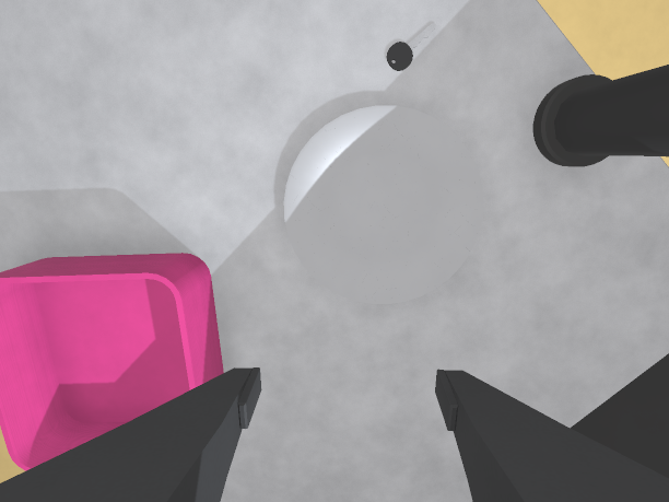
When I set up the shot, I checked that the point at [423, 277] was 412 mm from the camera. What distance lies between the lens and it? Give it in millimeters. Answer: 412 mm.
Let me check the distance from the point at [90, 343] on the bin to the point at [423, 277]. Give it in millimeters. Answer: Around 415 mm.
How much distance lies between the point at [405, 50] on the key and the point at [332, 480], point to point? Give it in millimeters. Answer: Around 542 mm.
